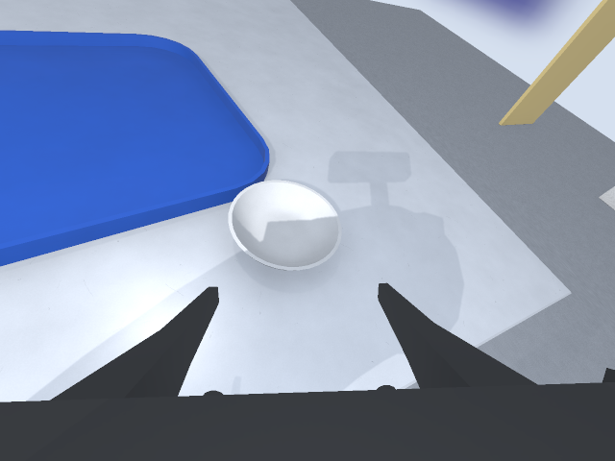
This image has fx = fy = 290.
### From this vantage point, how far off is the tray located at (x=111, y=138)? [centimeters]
28.8

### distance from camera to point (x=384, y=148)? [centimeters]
40.8

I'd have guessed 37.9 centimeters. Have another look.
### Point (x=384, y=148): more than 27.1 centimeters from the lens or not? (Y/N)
Y

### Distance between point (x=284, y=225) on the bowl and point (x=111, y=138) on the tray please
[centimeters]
19.6

